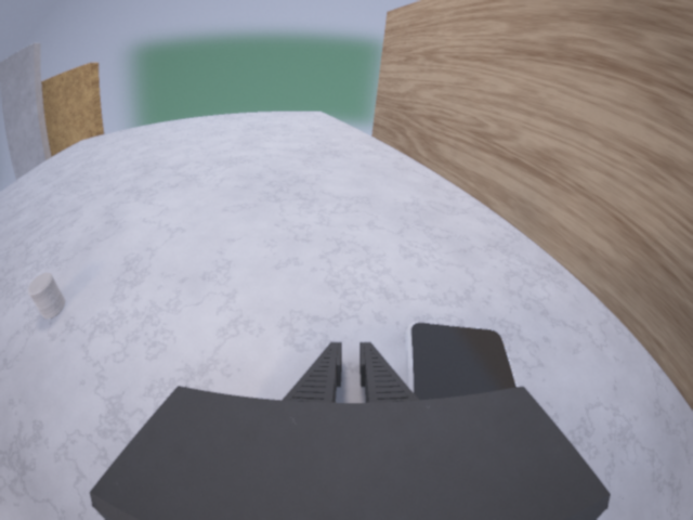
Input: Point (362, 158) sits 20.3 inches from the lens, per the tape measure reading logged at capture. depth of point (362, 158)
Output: 20.3 inches
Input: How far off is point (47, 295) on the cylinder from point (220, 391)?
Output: 6.6 inches
